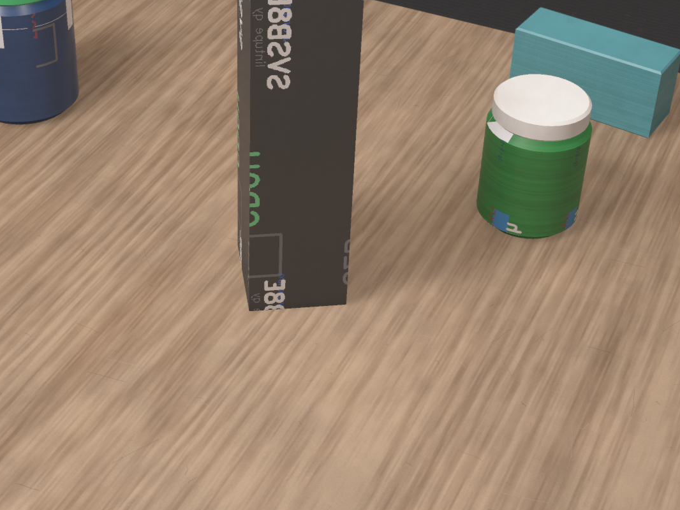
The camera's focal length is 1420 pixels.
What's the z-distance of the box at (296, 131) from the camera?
0.818 m
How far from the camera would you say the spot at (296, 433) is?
0.81 m
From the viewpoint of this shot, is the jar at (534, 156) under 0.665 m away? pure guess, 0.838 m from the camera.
no
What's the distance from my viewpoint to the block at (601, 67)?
1.067 m
